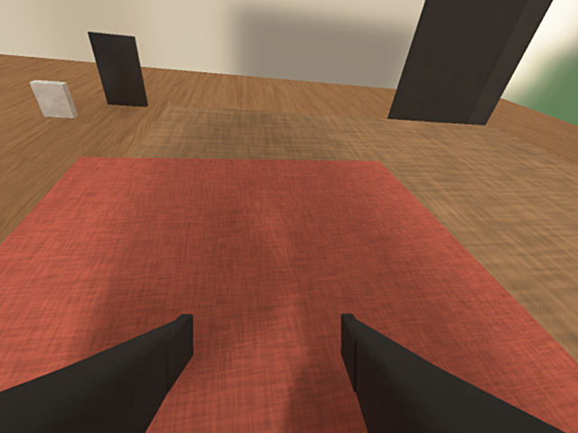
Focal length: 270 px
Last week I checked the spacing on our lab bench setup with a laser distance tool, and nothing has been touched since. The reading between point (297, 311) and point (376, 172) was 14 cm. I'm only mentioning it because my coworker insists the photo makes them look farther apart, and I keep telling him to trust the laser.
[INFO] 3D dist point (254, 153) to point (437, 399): 20 cm
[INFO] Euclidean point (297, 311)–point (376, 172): 14 cm
